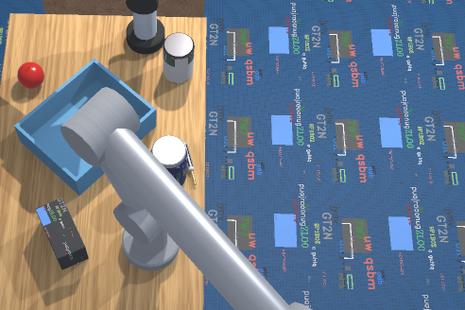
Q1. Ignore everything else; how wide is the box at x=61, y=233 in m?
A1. The physical width of the box at x=61, y=233 comes out to 0.06 m.

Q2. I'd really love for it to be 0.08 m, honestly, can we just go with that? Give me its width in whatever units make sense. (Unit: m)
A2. Width-wise, the box at x=61, y=233 comes in at 0.06 m.

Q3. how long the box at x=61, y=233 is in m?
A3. The span of the box at x=61, y=233 along its longest direction is 0.14 m.

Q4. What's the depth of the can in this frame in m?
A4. The depth of the can is 1.69 m.

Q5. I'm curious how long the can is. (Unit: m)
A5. The longest visible dimension of the can is 0.12 m.

